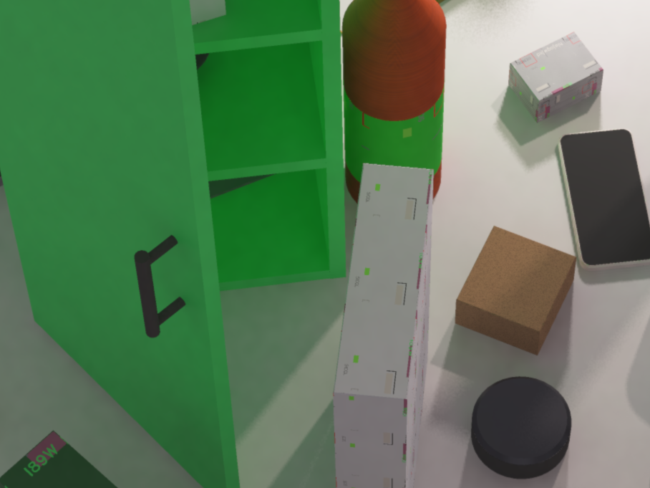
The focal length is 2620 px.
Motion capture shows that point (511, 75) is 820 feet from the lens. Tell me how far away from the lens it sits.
I think there's been a mix-up: it looks like 8 feet, not 820 feet.

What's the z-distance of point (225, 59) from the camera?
7.3 feet.

